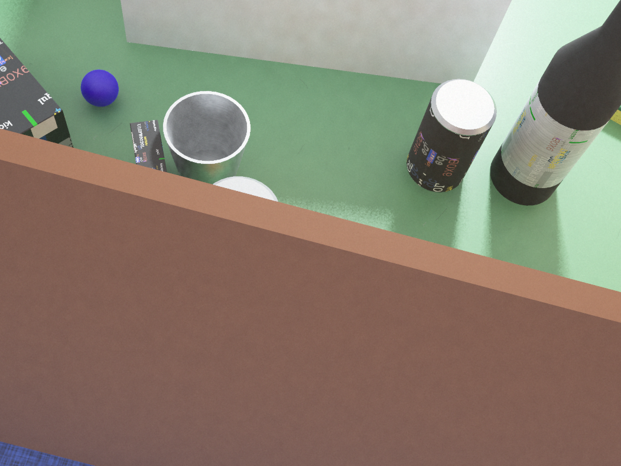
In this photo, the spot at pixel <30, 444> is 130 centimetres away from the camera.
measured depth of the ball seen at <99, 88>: 76.5 centimetres
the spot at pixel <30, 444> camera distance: 130 centimetres
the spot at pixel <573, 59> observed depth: 63.8 centimetres
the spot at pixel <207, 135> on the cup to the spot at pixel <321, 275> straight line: 33.7 centimetres
